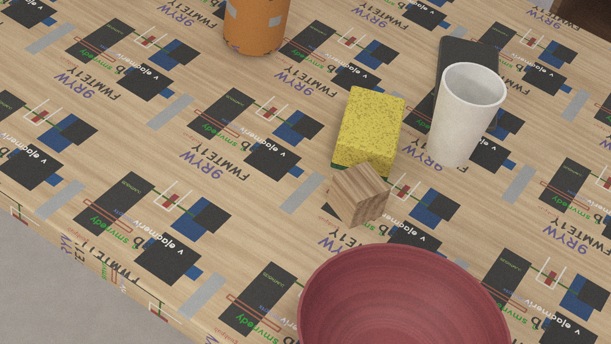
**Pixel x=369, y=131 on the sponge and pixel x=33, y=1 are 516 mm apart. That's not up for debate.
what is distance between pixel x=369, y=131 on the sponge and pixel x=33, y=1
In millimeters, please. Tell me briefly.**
Straight line: 516 mm.

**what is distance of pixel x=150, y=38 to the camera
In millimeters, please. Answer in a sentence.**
That's 1302 mm.

